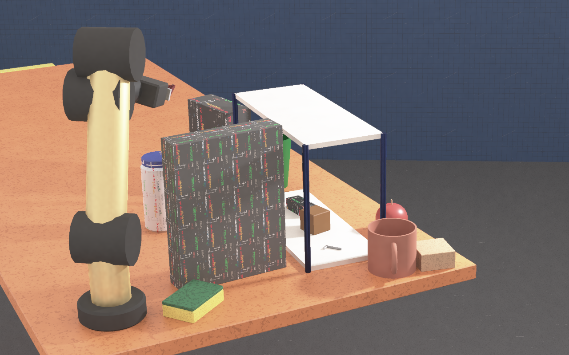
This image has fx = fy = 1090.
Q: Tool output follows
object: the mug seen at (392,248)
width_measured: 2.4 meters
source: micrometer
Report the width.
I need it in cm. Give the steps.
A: 2.4 meters can't be right, so I'll go by the picture.
Depth ≈ 196.7 cm
Endpoints: (367, 248), (416, 248)
Apparent size = 416 - 367 = 49 px
Real size = depth * apparent size / focal length = 196.7 * 49 / 1090 = 8.8 cm
